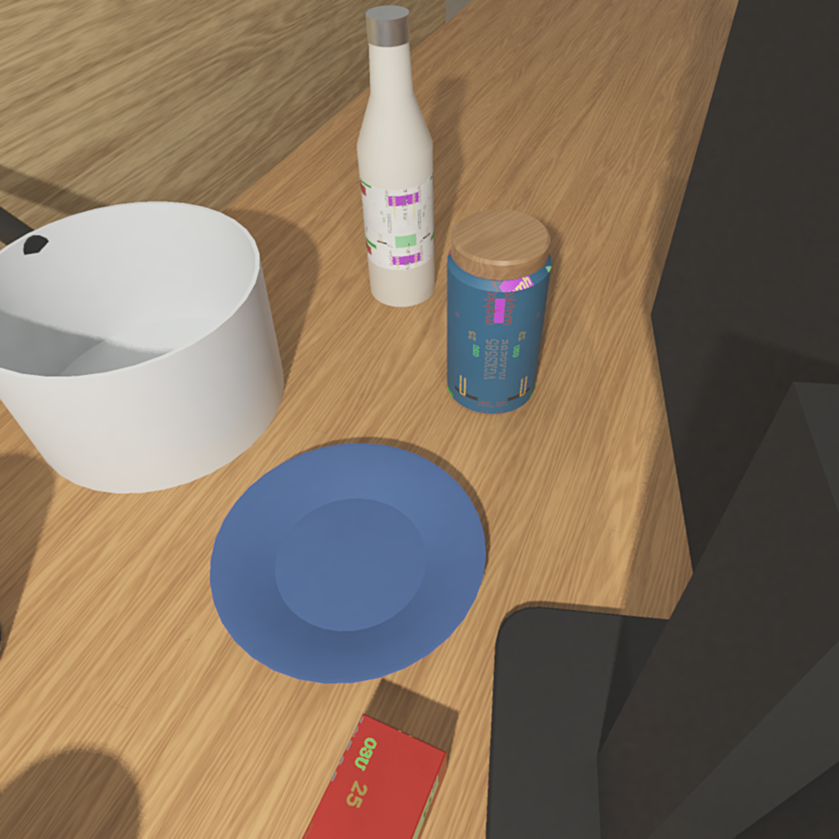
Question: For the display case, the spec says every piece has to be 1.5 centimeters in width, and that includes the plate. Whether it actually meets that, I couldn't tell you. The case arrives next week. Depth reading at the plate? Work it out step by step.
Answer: Actual span: about 16.9 cm
Edges: (211, 563), (484, 563)
Span in pixels = 484 - 211 = 273 px
Focal length: about 690 px
Distance from the camera = focal length * actual span / span in pixels = 690 * 16.9 / 273 = 42.7 cm
